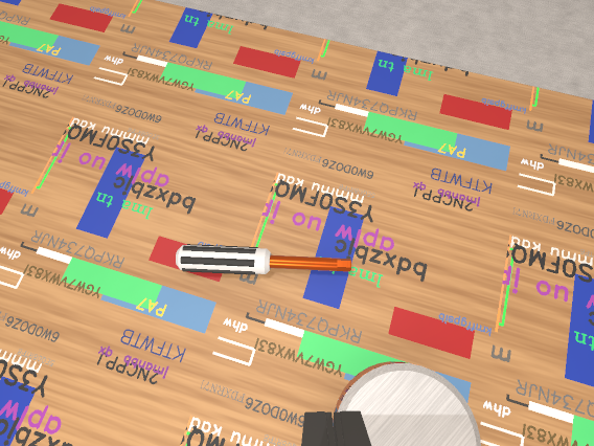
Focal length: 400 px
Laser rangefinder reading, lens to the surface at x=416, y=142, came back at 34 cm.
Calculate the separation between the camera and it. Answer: 34 cm.
